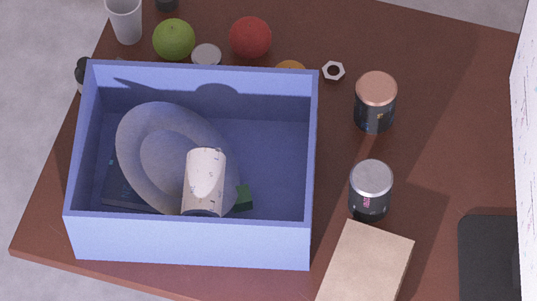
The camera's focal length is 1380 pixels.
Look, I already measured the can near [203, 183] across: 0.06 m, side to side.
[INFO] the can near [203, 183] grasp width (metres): 0.06
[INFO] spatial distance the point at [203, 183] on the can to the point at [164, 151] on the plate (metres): 0.13
